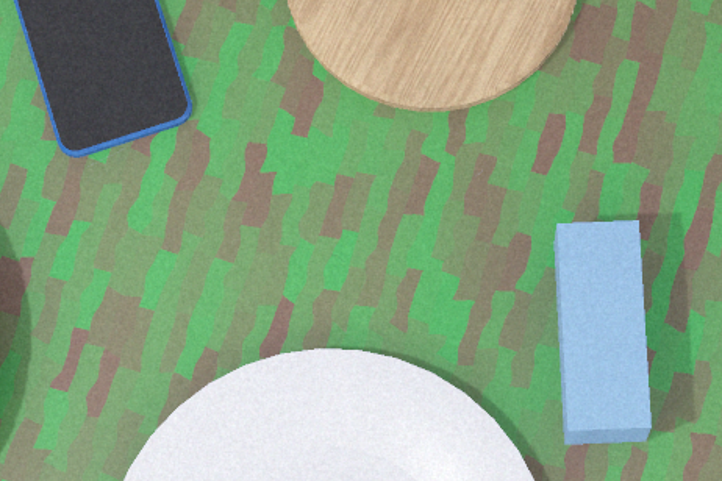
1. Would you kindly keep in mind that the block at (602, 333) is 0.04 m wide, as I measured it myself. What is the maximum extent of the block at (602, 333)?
approximately 0.11 m
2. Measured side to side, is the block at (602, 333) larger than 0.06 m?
no
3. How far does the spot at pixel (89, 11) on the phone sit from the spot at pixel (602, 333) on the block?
approximately 0.31 m
